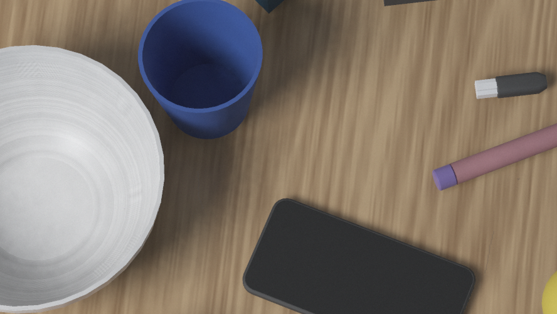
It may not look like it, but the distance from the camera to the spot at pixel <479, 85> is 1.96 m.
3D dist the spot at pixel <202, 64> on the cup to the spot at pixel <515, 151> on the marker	0.3 m.
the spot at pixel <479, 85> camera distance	1.96 m.
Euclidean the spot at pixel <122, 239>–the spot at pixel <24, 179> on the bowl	0.12 m.
